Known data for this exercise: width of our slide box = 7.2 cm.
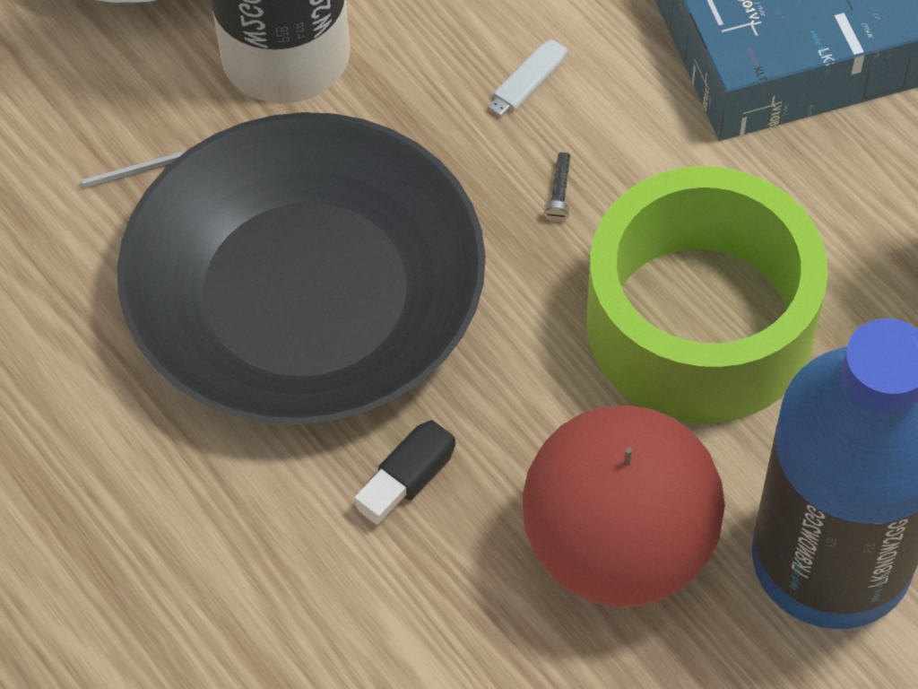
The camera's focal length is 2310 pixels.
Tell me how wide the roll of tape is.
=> 9.6 cm.
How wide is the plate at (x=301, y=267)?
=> 15.6 cm.
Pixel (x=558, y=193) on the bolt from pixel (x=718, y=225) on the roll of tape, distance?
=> 7.4 cm.
